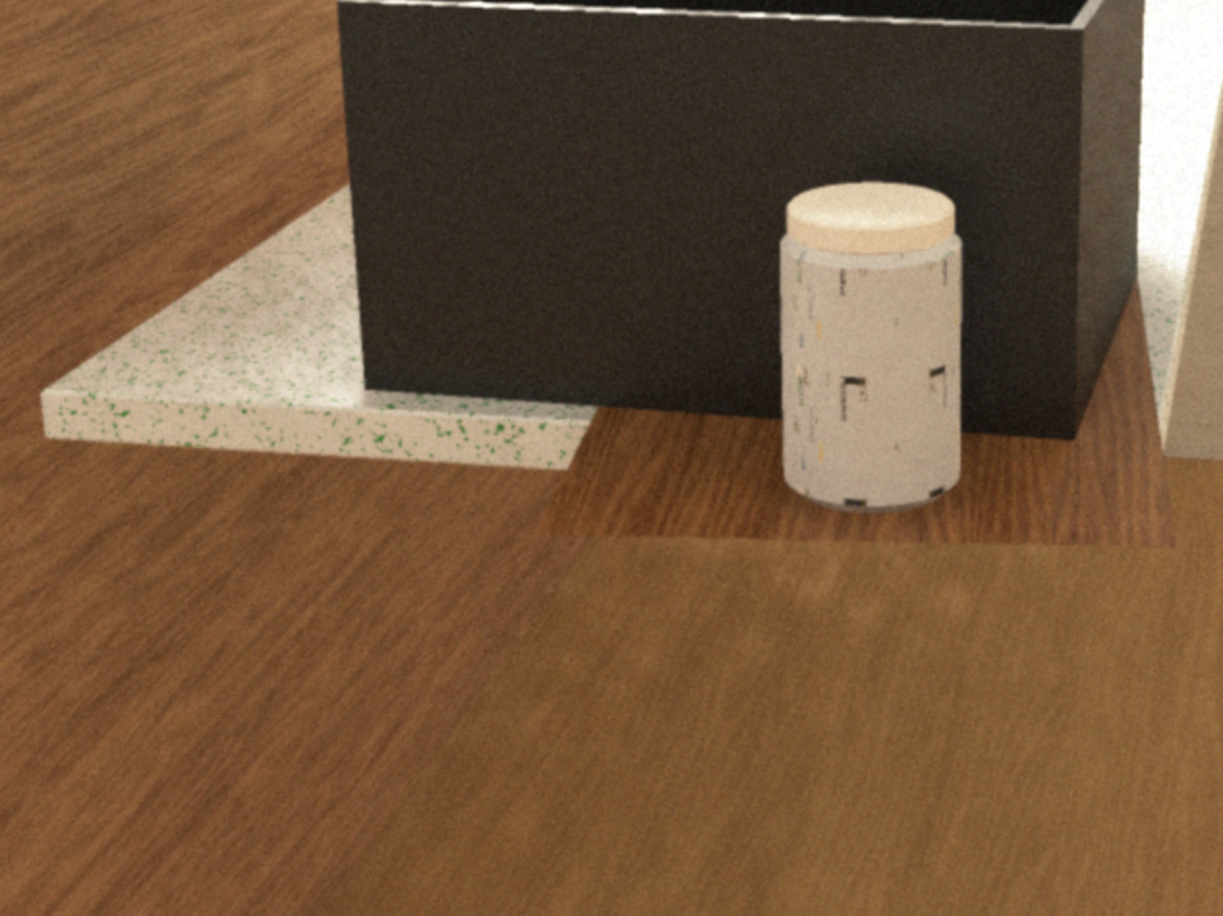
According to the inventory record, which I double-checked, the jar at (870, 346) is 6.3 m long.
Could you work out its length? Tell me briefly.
I think there's been a mix-up: it looks like 6.3 inches, not 6.3 m.
